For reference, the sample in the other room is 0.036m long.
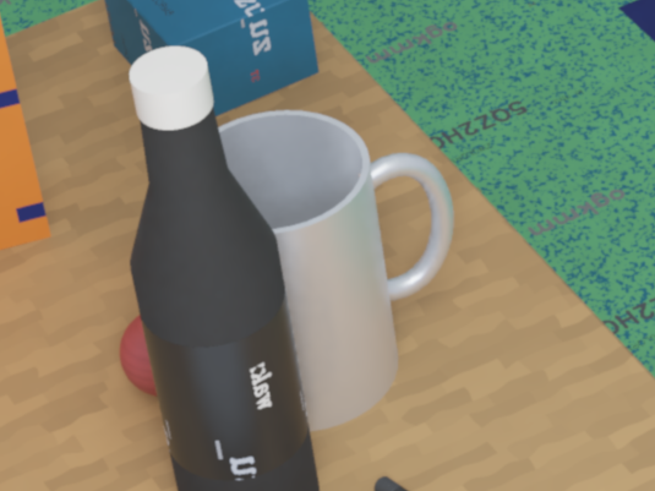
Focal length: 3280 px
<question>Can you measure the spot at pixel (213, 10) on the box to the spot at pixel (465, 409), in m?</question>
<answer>0.27m</answer>
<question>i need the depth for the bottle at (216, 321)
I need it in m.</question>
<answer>1.3m</answer>
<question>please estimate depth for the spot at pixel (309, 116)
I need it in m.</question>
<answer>1.42m</answer>
